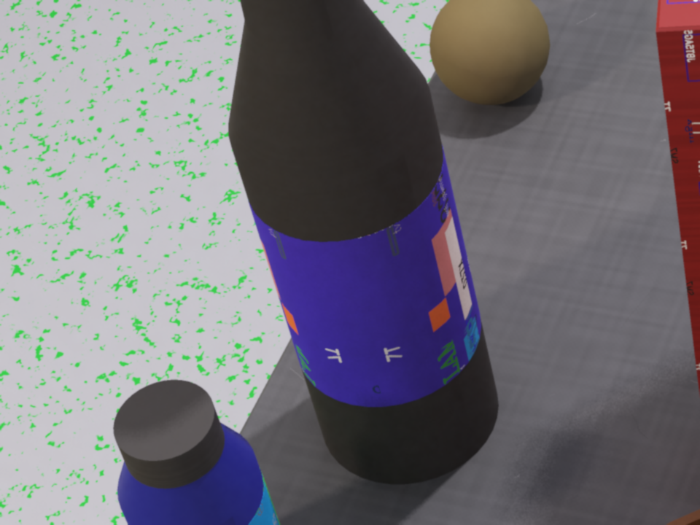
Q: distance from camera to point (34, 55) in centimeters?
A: 191.9
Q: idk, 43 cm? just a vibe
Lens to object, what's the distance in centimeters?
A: 191.9
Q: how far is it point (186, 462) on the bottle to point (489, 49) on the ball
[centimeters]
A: 24
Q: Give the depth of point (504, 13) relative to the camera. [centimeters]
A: 80.4
